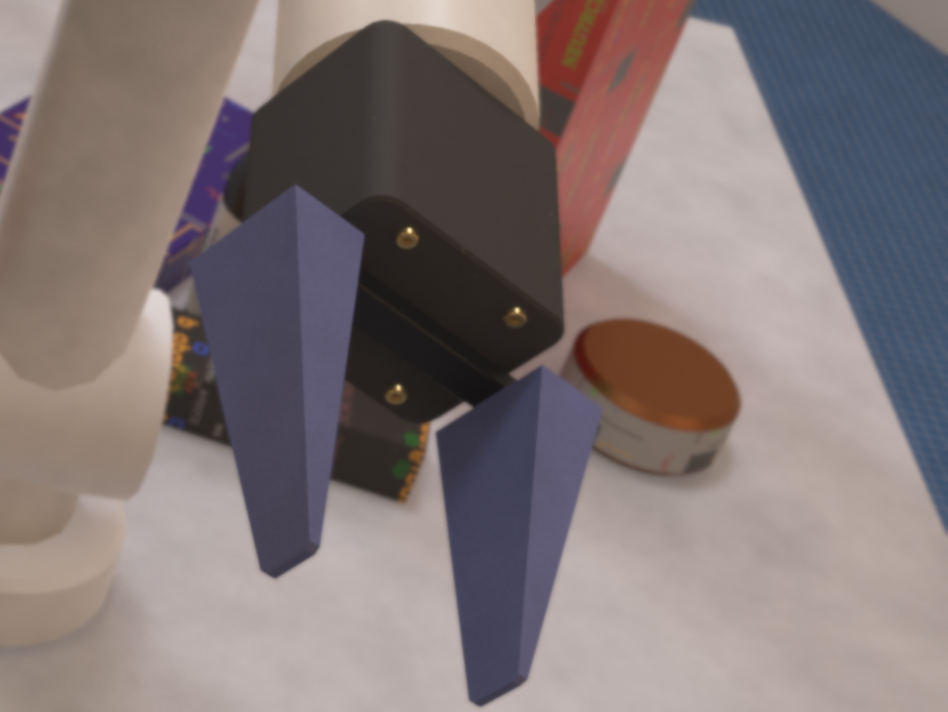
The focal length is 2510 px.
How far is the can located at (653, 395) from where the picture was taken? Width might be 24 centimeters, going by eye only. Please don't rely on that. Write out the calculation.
True size ≈ 8.3 cm
Opposite edges: (567, 357), (727, 437)
Apparent size = √((727 − 567)² + (437 − 357)²) = 179 px
Depth = focal length × true size ÷ apparent size = 2510 × 8.3 ÷ 179 = 116.4 cm
